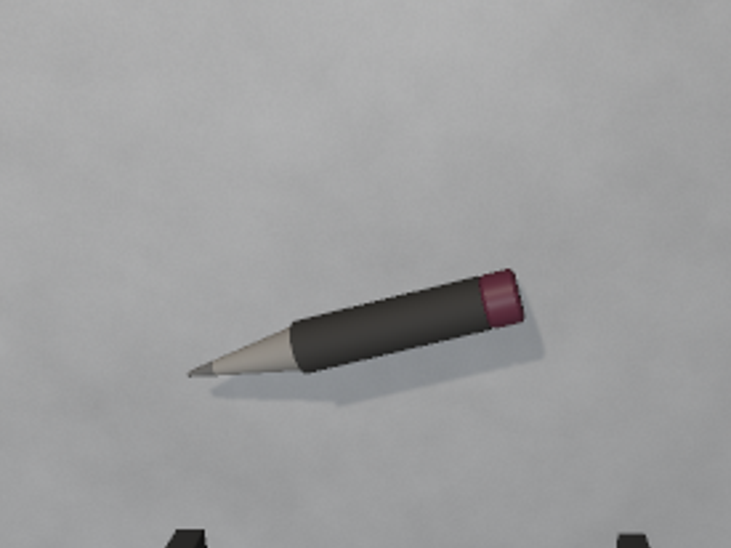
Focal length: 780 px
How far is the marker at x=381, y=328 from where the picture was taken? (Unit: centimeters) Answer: 21.7 centimeters.
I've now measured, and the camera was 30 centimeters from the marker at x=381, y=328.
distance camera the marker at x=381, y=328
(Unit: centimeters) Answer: 30 centimeters.
